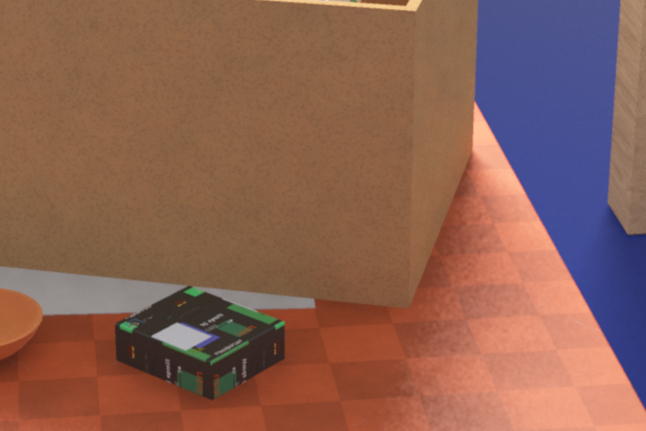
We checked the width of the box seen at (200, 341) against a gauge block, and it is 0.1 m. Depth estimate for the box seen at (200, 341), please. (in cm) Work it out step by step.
Real size = 10.0 cm (as stated)
Opposite edges: (129, 316), (266, 367)
Size in pixels = √((266 - 129)² + (367 - 316)²) = 146 px
Focal length ≈ 2120 px
Distance from the camera = focal length × real size / size in pixels = 2120 × 10.0 / 146 = 145.2 cm
